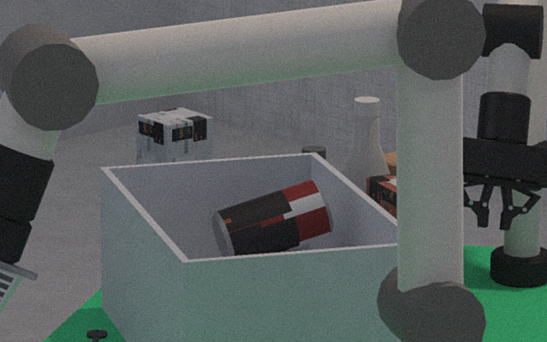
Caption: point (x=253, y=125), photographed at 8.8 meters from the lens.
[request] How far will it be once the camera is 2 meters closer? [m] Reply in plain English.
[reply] That comes to 6.8 meters.
